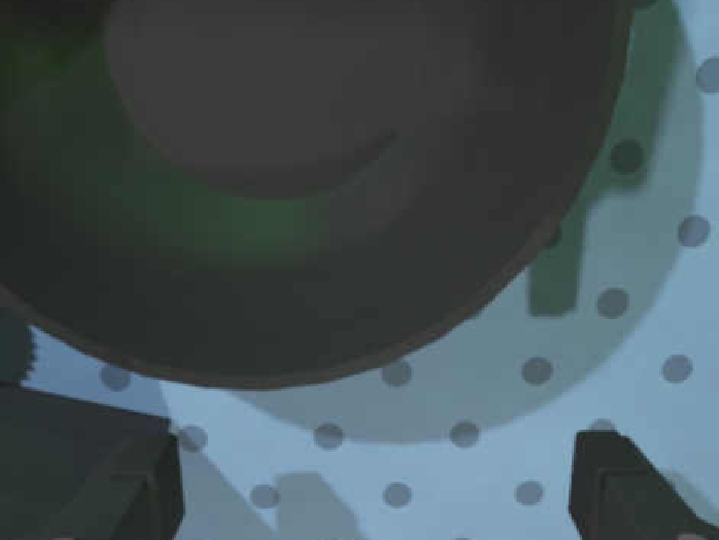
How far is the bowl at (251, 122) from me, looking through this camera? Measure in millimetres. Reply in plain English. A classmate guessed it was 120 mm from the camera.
Roughly 148 mm from the viewpoint.
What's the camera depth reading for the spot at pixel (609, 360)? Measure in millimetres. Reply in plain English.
Looks like 165 mm.
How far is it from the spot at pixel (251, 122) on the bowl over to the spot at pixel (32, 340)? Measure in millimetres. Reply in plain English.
About 80 mm, straight-line.
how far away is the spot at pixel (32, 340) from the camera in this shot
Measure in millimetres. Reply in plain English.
About 167 mm from the camera.
